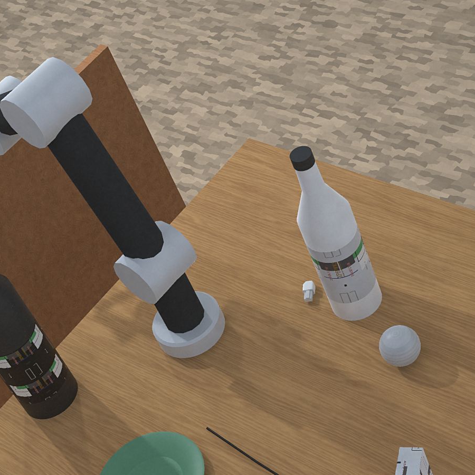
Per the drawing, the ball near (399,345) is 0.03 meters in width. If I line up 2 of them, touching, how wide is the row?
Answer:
That comes to 0.06 meters.
